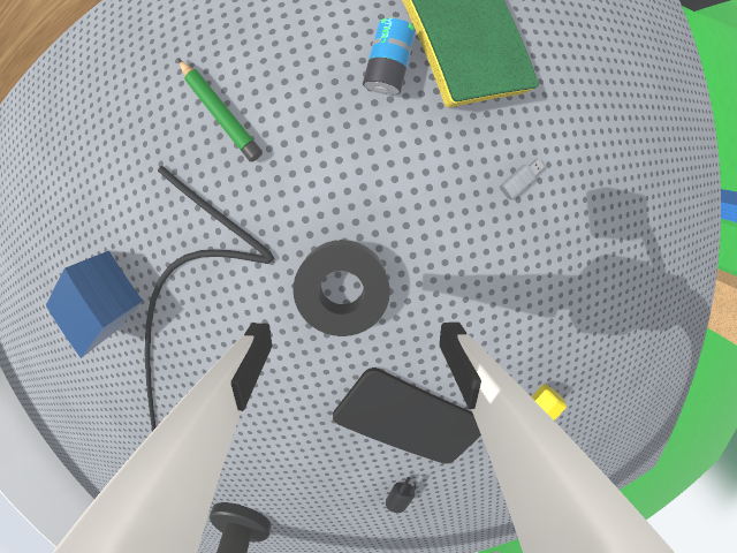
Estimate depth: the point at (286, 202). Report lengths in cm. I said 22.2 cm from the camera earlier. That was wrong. 21.5
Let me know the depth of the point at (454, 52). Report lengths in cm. 16.4
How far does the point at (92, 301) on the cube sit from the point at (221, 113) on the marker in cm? 17.4
